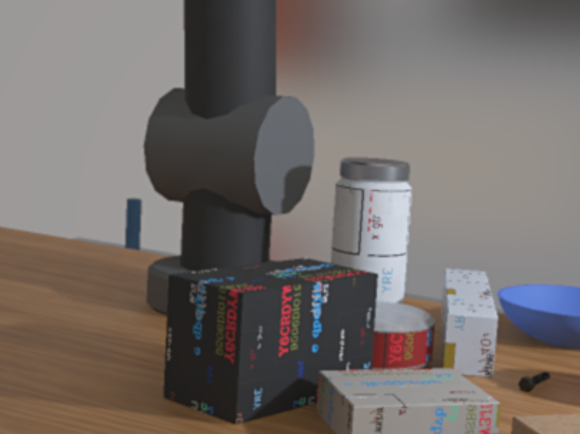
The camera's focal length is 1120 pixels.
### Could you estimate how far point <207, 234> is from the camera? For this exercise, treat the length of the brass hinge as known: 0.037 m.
0.906 m

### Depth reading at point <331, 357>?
0.697 m

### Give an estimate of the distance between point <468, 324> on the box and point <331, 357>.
0.123 m

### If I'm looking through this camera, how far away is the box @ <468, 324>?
0.771 m

